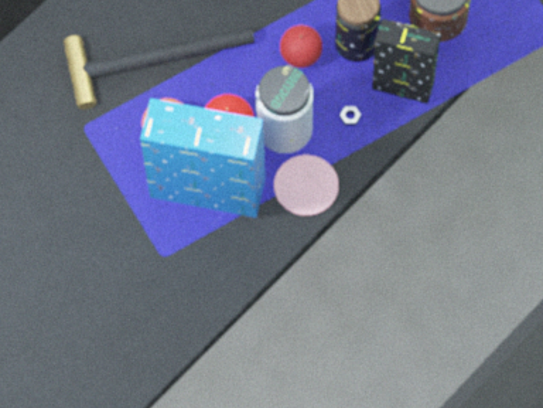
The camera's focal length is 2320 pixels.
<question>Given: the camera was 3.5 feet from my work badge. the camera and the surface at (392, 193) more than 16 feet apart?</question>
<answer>No.</answer>
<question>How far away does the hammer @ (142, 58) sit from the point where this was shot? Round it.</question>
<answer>I'd say 11 feet.</answer>
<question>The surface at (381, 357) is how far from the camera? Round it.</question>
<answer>14 feet or so.</answer>
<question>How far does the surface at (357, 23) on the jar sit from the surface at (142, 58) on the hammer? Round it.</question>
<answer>It comes to 1 foot.</answer>
